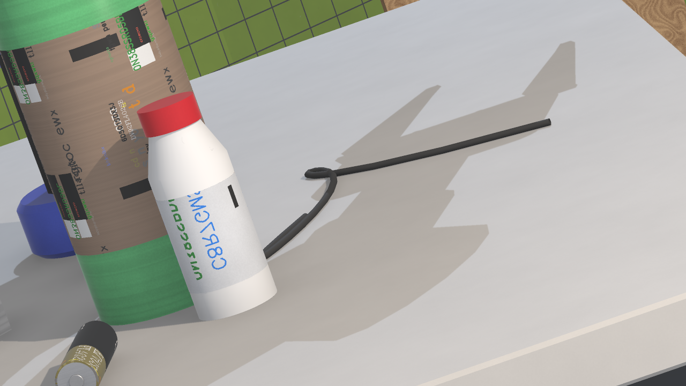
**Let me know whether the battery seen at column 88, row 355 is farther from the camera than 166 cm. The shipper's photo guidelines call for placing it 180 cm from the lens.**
no

